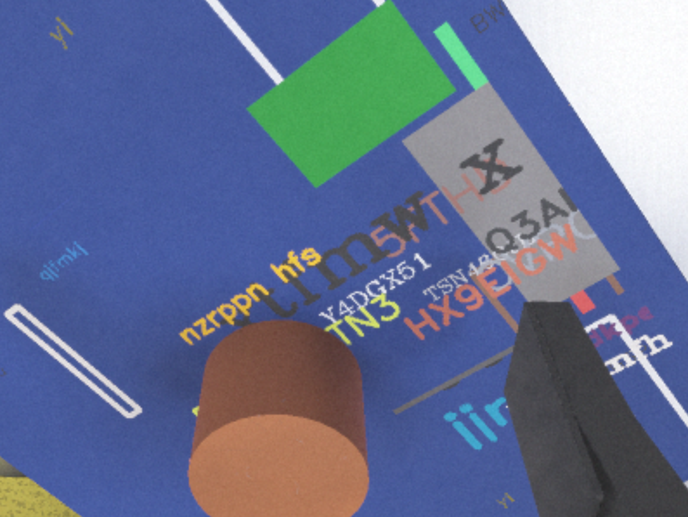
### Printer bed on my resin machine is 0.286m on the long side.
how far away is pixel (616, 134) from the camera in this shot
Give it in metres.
0.18m

